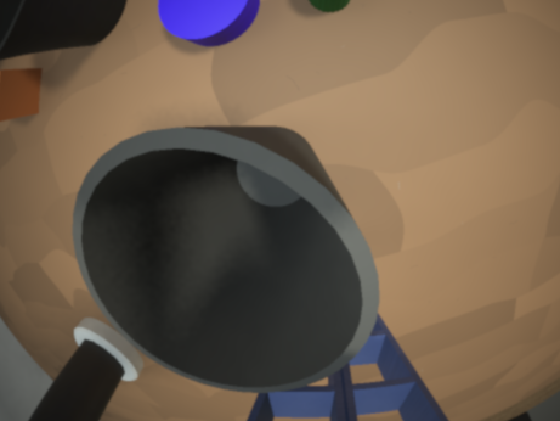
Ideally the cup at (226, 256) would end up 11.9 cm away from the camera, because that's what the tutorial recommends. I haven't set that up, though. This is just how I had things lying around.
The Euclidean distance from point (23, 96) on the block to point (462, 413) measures 61.1 cm.
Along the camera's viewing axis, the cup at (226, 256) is 10.3 cm out.
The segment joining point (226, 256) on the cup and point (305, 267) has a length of 3.3 cm.
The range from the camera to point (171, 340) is 6.5 cm.
